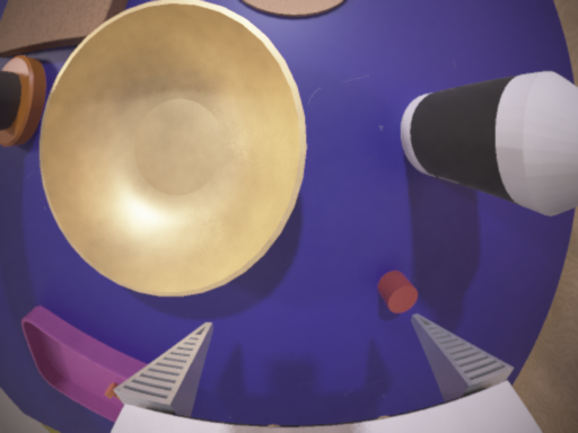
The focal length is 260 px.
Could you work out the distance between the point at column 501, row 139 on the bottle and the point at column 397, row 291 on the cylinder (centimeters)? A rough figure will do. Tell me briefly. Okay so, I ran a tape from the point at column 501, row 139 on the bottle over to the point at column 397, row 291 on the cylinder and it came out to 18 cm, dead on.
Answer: You said it's 18 cm.
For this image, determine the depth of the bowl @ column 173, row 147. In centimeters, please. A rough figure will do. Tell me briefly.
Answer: 22 cm.
